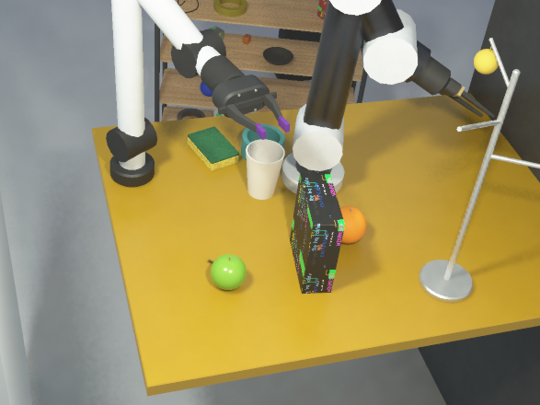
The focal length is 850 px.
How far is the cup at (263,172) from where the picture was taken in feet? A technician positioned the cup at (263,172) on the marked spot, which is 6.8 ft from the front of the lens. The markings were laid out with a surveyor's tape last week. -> 6.8 ft
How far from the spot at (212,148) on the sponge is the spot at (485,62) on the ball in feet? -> 2.7 ft
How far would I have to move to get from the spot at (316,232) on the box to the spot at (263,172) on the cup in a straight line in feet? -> 1.1 ft
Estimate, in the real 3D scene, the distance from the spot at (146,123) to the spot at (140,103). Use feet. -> 0.3 ft
